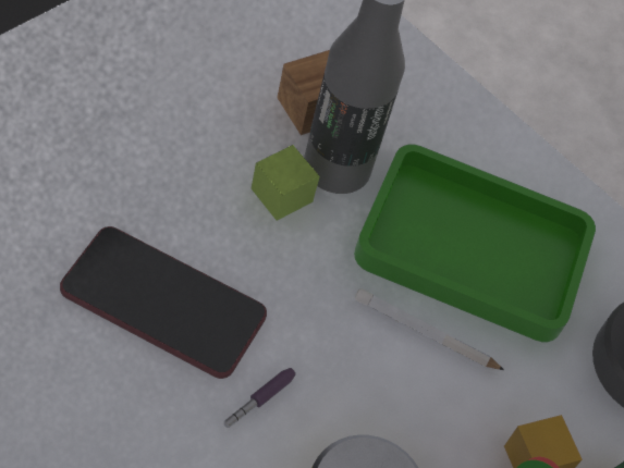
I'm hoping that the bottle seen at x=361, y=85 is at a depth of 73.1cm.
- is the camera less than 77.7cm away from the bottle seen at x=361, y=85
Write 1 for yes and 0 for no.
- 0
